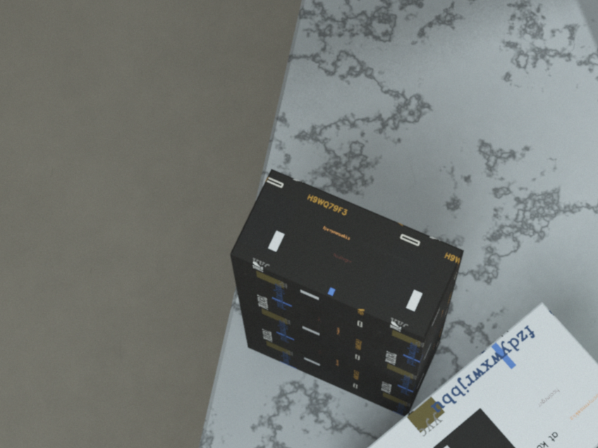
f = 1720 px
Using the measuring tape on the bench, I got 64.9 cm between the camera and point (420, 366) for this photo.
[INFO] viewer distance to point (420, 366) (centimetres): 64.9
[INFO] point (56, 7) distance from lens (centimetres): 144.2
